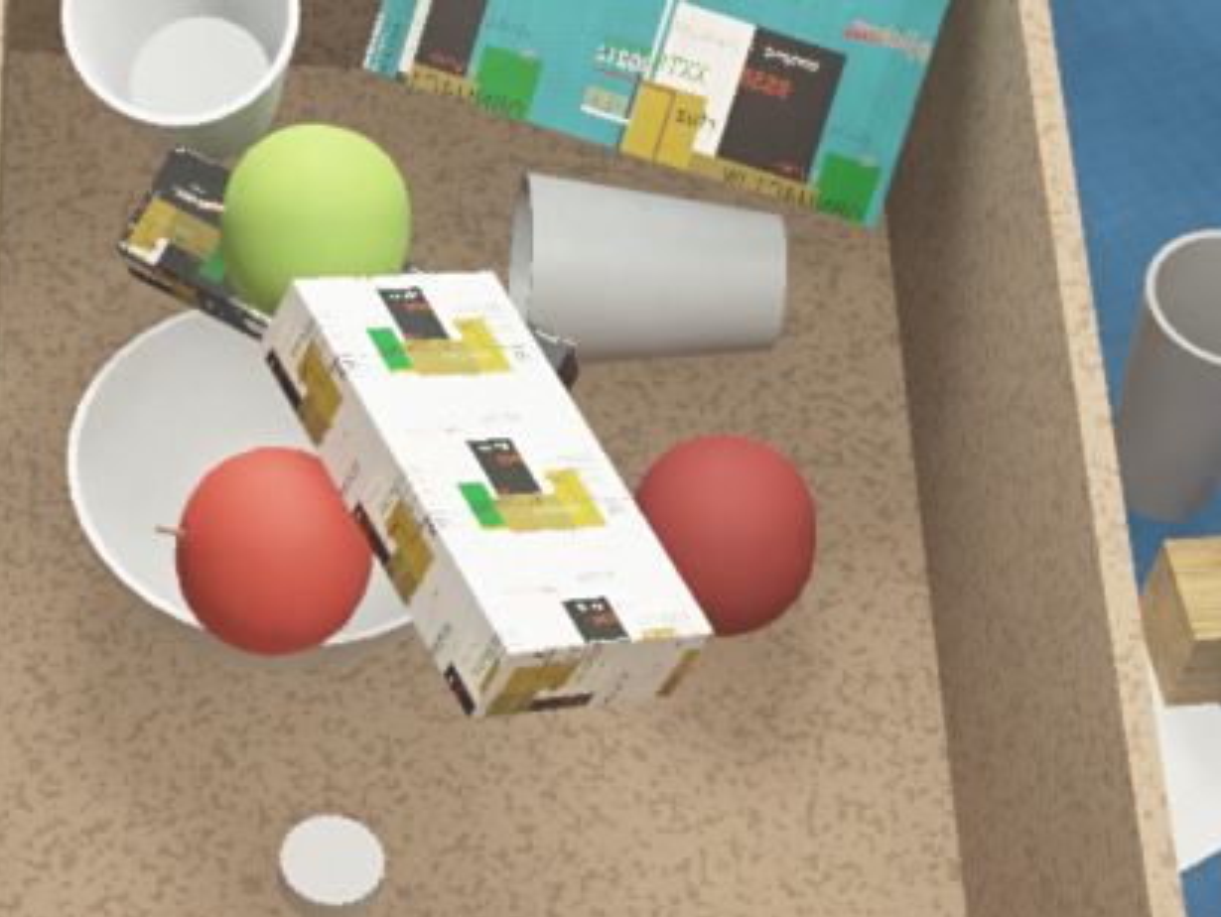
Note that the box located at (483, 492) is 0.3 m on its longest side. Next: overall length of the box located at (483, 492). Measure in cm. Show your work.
Physical size: about 30.0 cm (given)
No estimate is needed, so the answer is 30.0 cm.
